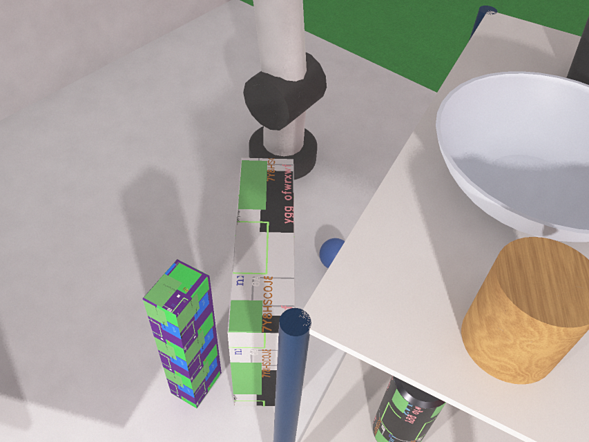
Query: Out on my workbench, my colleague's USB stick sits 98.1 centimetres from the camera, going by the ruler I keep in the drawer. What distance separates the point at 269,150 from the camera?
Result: 83.3 centimetres
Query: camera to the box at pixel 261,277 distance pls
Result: 52.4 centimetres
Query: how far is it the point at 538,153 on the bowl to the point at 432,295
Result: 16.5 centimetres
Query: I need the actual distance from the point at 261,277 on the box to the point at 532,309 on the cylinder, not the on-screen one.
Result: 30.2 centimetres
